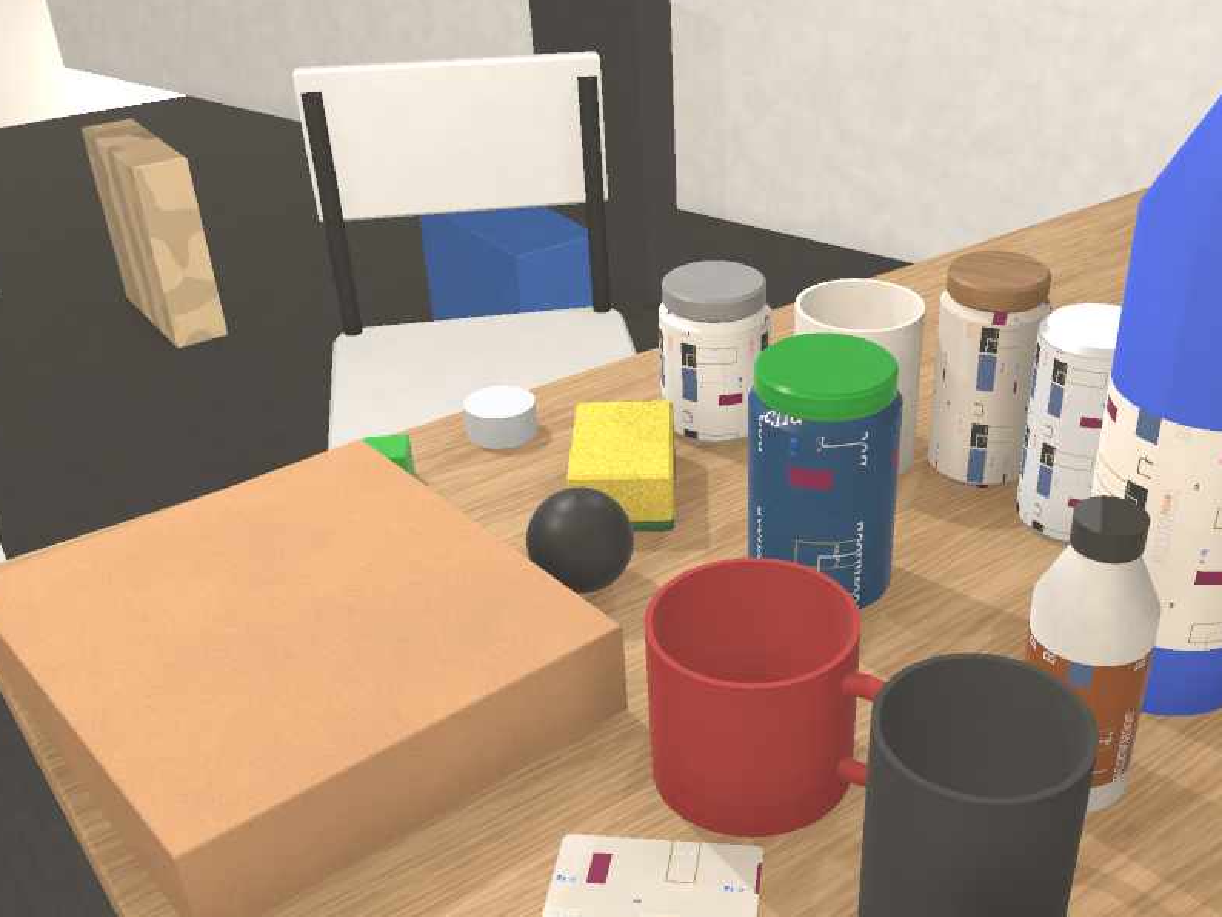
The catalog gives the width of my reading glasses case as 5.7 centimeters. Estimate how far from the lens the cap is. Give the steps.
Actual size ≈ 4.4 cm
Opposite edges: (465, 417), (536, 417)
Size in the image = 536 − 465 = 71 px
Focal length ≈ 1370 px
Depth = focal length × actual size ÷ size in the image = 1370 × 4.4 ÷ 71 = 84.9 cm
